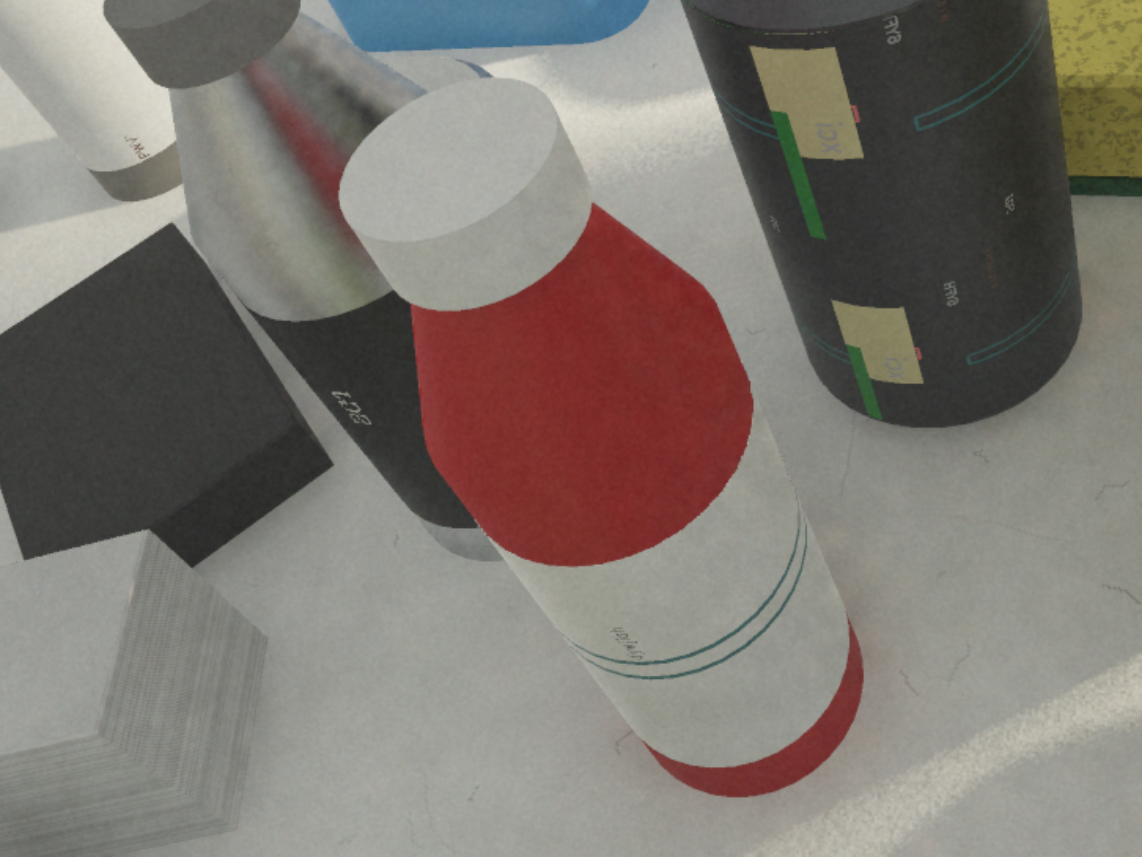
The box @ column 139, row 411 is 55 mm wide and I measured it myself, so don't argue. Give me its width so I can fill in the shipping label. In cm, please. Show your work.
Physical size = 5.5 cm, as given
Answer: 5.5 cm
